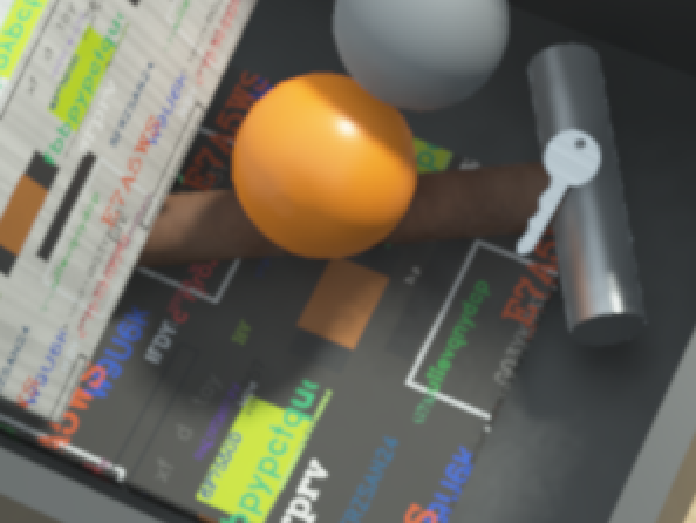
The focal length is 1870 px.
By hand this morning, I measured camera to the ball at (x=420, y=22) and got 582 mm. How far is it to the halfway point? 291 mm
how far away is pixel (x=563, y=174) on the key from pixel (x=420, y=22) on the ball Roughly 101 mm
